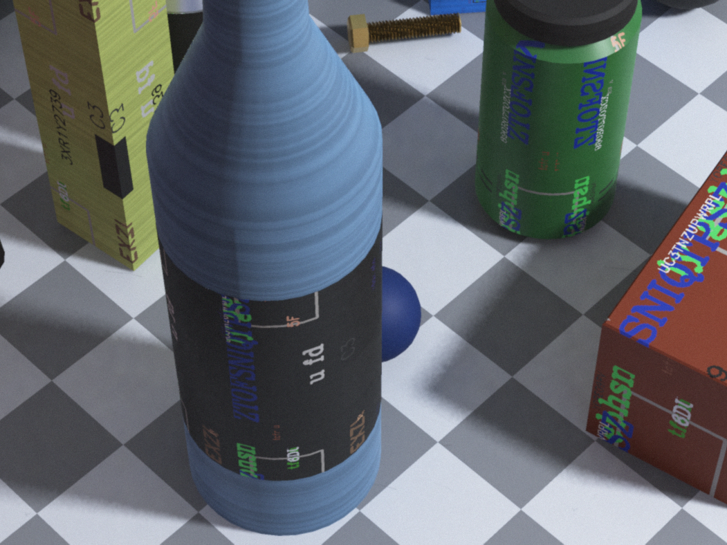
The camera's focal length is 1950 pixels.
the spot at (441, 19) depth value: 905 mm
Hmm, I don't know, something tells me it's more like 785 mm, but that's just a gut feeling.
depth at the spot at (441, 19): 905 mm
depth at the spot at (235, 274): 622 mm
